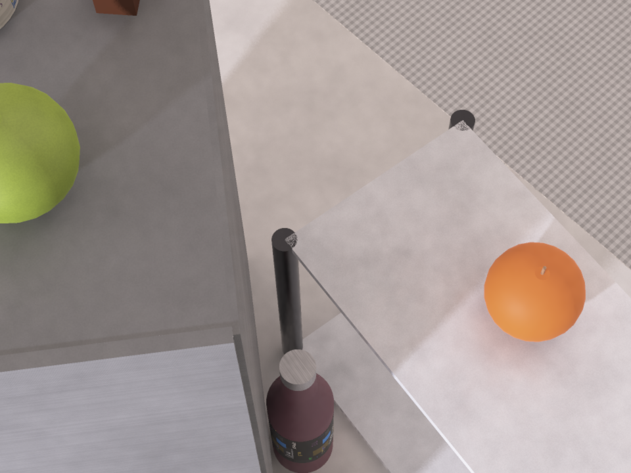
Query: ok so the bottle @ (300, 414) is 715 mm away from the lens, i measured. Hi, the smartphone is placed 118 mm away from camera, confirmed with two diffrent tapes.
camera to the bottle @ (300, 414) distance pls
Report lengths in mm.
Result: 715
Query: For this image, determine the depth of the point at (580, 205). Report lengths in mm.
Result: 1440
